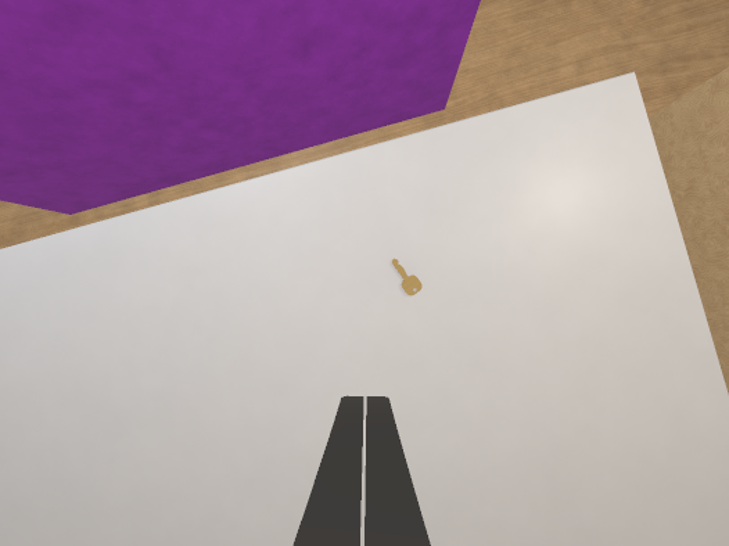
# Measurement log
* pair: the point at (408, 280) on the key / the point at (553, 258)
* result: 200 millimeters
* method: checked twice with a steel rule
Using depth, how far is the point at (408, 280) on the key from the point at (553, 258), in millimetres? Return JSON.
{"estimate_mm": 200}
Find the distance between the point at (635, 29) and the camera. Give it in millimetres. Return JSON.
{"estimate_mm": 1331}
